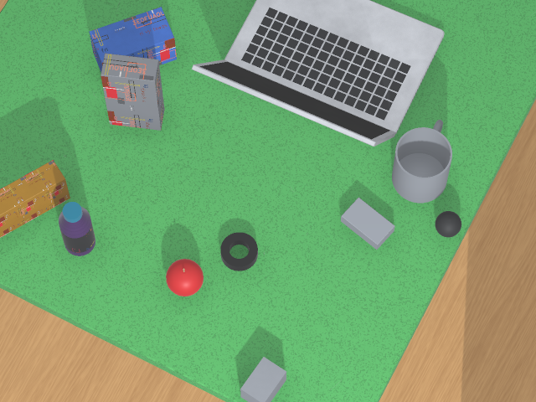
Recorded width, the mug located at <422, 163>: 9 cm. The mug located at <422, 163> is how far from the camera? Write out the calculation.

Actual size: about 9.0 cm (as stated)
Opposite edges: (394, 156), (450, 164)
Apparent size = sqrt((450 - 394)^2 + (164 - 156)^2) = 57 px
Focal length: about 1890 px
Distance from the camera = focal length * actual size / apparent size = 1890 * 9.0 / 57 = 298.4 cm
